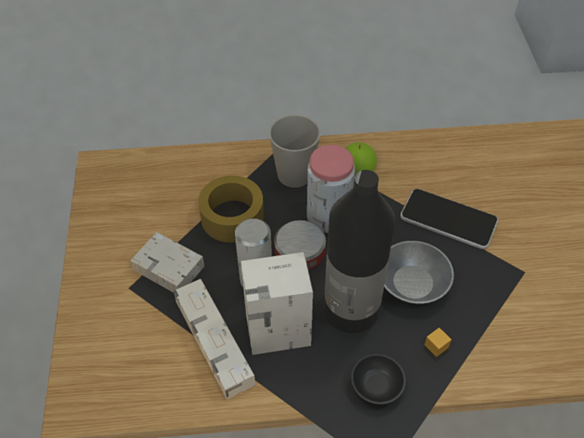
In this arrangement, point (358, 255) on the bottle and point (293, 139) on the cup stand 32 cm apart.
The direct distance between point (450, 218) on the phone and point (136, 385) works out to 46.8 cm.
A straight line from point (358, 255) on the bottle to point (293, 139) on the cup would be 32 cm long.
